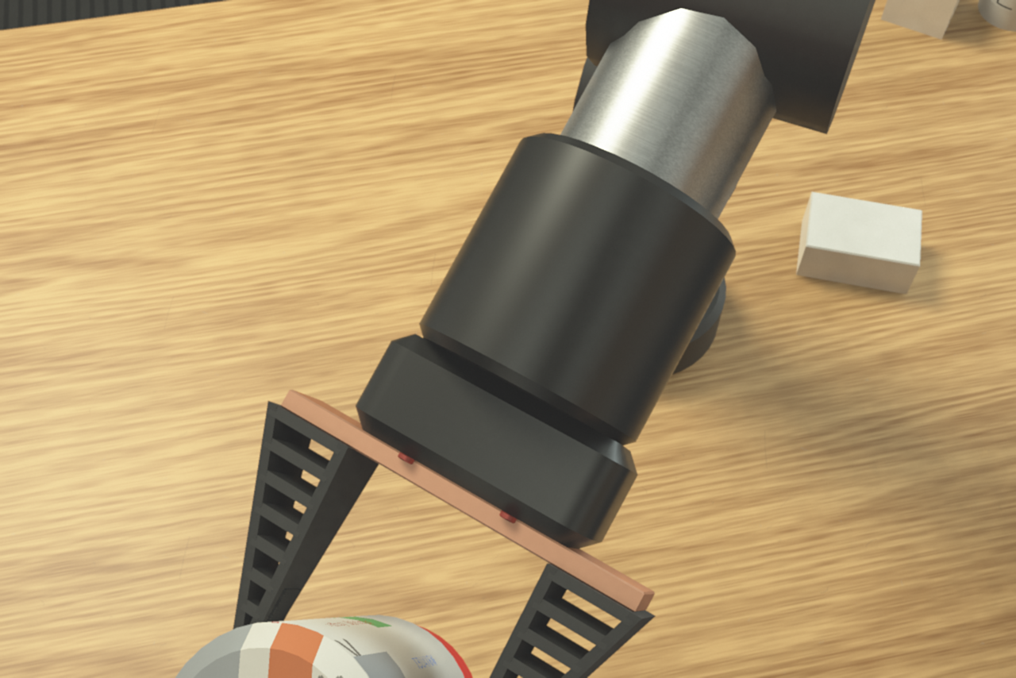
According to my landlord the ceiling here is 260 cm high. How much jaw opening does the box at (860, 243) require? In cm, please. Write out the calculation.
Distance from the camera ≈ 67.9 cm
Endpoints: (800, 232), (920, 253)
Size in pixels = √((920 - 800)² + (253 - 232)²) = 122 px
Focal length ≈ 1210 px
Real size = distance from the camera × size in pixels / focal length = 67.9 × 122 / 1210 = 6.8 cm
